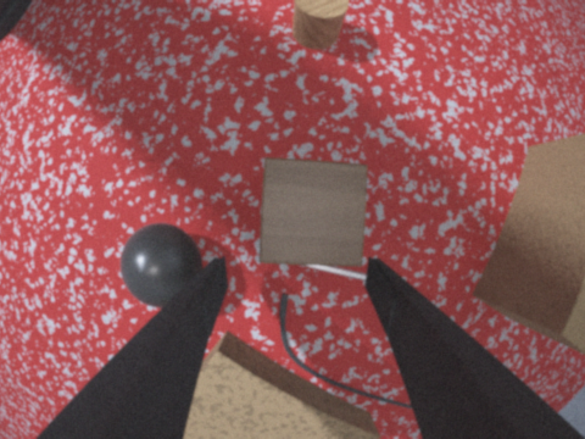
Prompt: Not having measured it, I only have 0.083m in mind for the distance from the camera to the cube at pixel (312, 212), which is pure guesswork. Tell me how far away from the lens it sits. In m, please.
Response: 0.109

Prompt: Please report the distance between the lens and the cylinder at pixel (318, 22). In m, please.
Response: 0.121

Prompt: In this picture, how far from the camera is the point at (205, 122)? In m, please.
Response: 0.148

